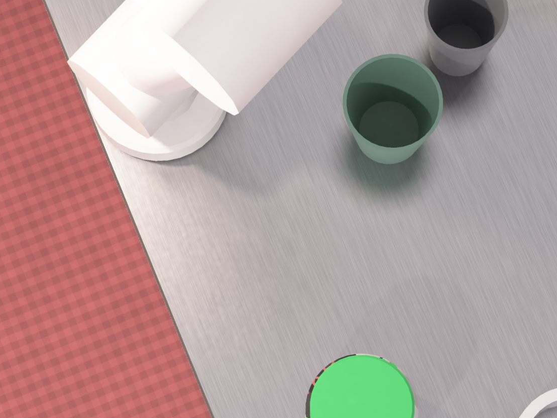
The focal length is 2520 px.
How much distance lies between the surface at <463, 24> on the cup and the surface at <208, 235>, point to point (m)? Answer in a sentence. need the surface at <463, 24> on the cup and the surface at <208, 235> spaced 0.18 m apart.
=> Taking depth into account, the surface at <463, 24> on the cup and the surface at <208, 235> are 0.27 m apart.
